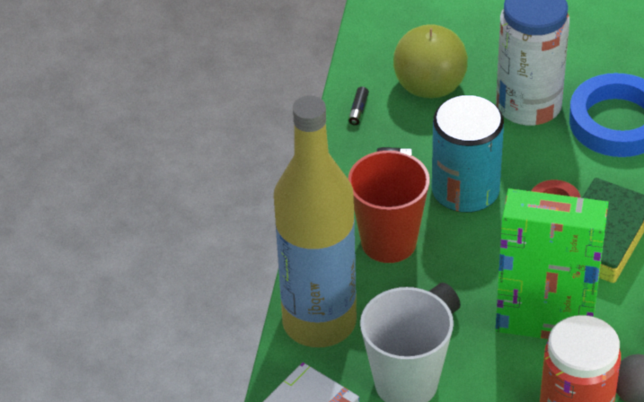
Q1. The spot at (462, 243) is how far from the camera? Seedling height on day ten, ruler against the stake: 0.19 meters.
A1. Measured from the camera, the spot at (462, 243) is 1.96 meters away.

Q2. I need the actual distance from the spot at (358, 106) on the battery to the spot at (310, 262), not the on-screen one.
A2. The Euclidean distance from the spot at (358, 106) on the battery to the spot at (310, 262) measures 0.36 meters.

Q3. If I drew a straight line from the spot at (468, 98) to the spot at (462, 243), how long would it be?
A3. Straight-line distance, the spot at (468, 98) to the spot at (462, 243): 0.15 meters.

